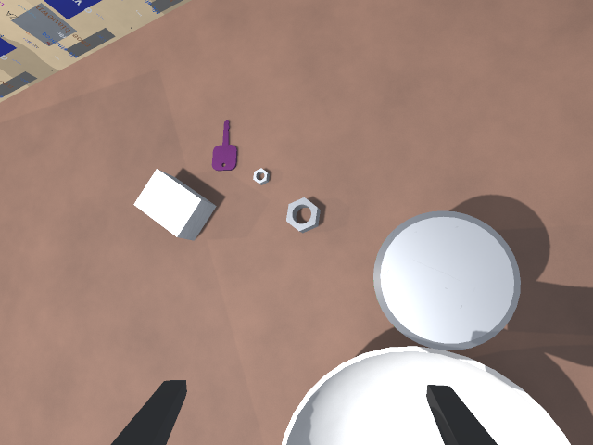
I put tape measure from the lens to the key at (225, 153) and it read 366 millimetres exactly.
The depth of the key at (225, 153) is 366 millimetres.
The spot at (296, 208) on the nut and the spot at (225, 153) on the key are 93 millimetres apart.
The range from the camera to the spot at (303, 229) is 325 millimetres.
